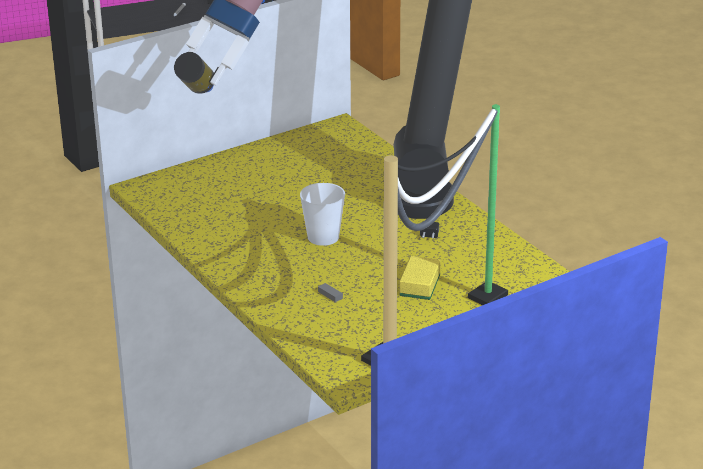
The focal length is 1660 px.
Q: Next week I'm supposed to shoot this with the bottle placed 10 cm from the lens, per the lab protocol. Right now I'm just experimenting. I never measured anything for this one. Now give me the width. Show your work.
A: Depth ≈ 328.4 cm
Opposite edges: (184, 83), (205, 63)
Size in pixels = √((205 - 184)² + (83 - 63)²) = 29 px
Actual size = depth × size in pixels / focal length = 328.4 × 29 / 1660 = 5.7 cm
